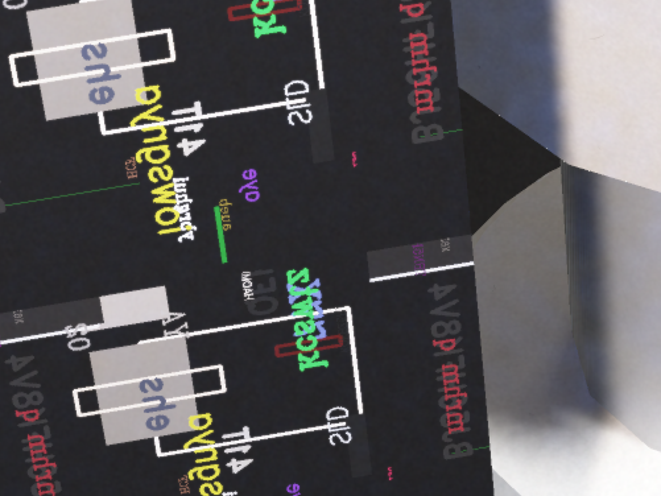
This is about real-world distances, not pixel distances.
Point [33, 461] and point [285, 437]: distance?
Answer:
About 34 mm
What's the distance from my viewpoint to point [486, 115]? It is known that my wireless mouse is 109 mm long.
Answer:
About 739 mm
